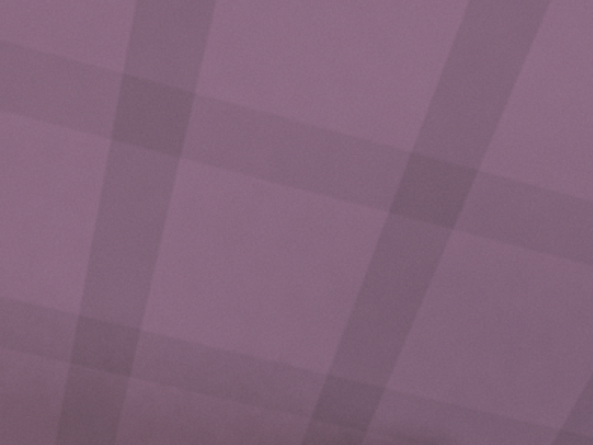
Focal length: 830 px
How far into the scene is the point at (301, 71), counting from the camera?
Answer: I'd say 10.1 centimeters.
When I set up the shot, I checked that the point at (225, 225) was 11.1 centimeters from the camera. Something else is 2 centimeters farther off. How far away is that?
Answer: It works out to 13.1 centimeters.
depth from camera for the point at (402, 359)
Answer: It's 12.1 centimeters away.
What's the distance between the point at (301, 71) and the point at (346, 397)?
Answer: 5.1 centimeters
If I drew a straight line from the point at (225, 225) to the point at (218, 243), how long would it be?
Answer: Straight line: 0.3 centimeters.
